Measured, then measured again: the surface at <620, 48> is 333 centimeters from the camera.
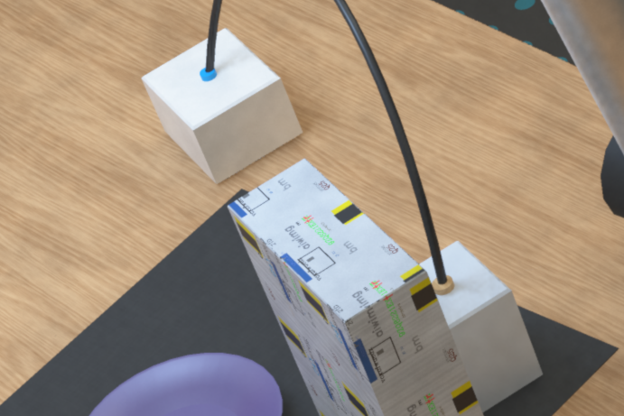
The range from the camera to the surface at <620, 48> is 333 centimeters.
